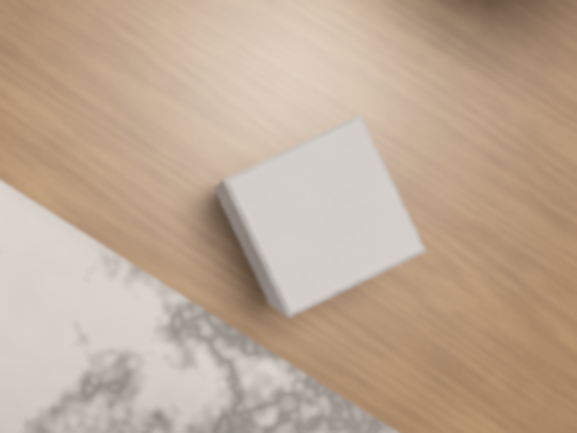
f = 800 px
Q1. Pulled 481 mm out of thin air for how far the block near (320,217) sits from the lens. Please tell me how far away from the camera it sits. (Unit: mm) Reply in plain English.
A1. The camera is separated from the block near (320,217) by 203 mm.

